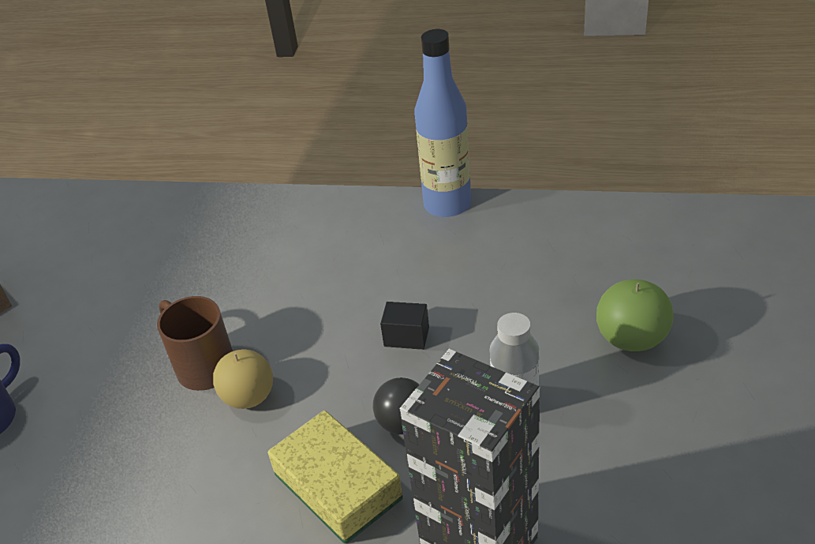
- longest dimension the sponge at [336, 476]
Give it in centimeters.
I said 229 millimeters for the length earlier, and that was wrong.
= 11.8
